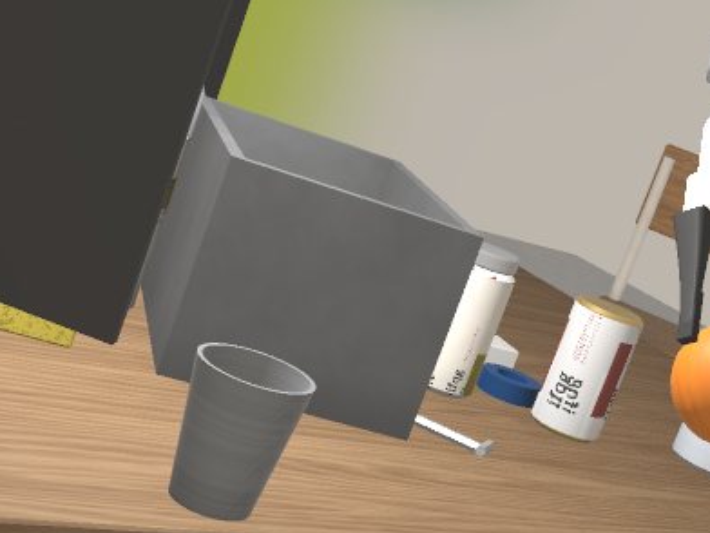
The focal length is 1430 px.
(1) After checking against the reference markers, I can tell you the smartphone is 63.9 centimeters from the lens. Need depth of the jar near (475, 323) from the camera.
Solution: It's 125.4 centimeters away.
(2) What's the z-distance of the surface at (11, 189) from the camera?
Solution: 81.2 centimeters or so.
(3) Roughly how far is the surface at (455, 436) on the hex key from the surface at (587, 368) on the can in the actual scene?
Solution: 17.9 centimeters or so.
